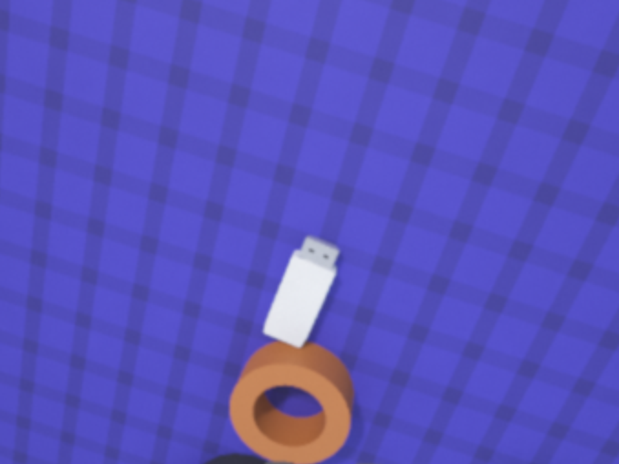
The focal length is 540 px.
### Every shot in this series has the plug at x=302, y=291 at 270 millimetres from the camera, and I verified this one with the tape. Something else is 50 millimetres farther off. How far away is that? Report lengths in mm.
320 millimetres

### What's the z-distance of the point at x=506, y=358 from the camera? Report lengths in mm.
Around 275 millimetres

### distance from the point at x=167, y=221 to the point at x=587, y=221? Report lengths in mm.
Around 206 millimetres

